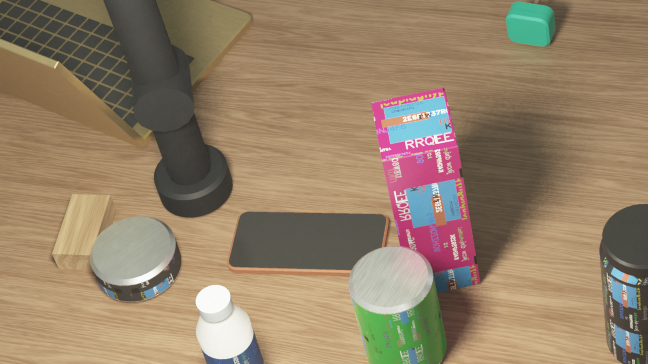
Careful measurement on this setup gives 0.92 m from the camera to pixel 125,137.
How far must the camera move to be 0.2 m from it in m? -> 0.72 m
